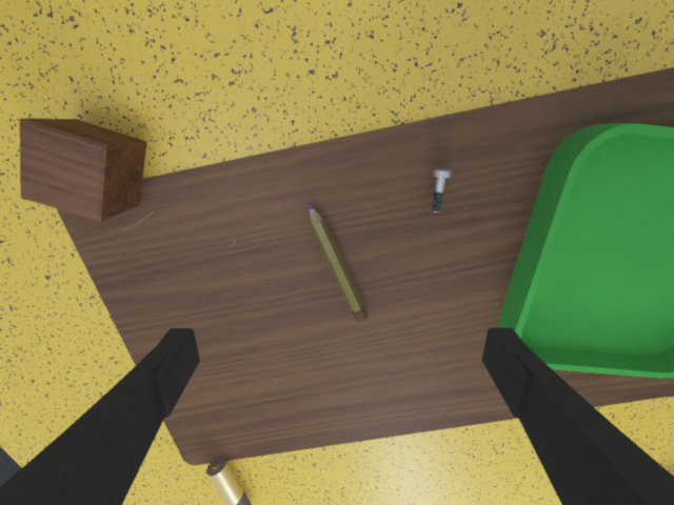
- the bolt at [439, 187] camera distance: 21.5 cm
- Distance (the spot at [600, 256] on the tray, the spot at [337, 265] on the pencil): 18.5 cm
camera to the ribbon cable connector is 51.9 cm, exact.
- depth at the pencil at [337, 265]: 23.3 cm
